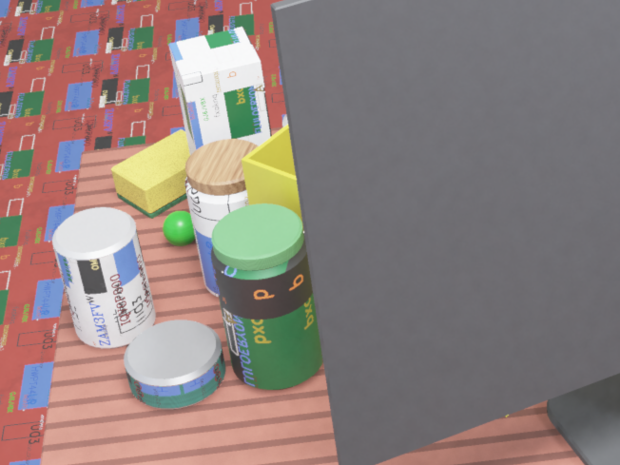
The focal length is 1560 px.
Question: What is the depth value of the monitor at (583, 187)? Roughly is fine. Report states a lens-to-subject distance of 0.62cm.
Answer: About 106cm, going by the photo. Is 0.62cm a typo?

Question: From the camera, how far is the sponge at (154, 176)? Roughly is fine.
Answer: 156cm

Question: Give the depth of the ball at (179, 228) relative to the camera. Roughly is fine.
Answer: 151cm

